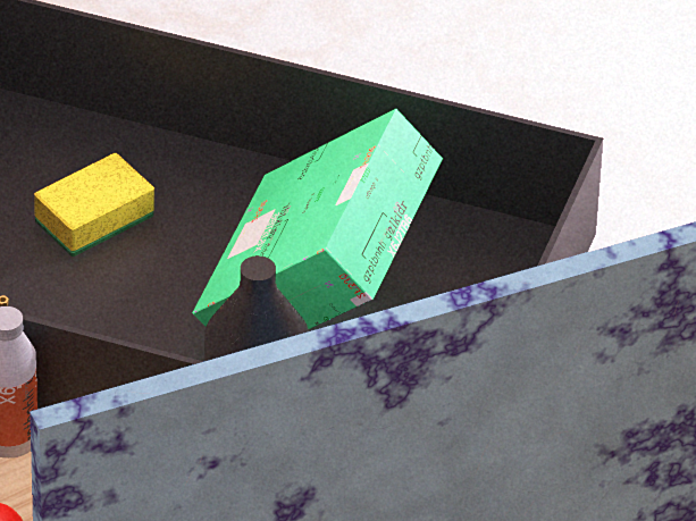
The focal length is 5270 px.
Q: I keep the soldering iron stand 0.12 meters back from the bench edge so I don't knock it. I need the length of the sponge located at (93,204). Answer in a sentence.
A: The longest visible dimension of the sponge located at (93,204) is 0.1 meters.
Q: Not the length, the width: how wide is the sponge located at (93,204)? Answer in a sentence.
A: The span of the sponge located at (93,204) from edge to edge is 0.07 meters.
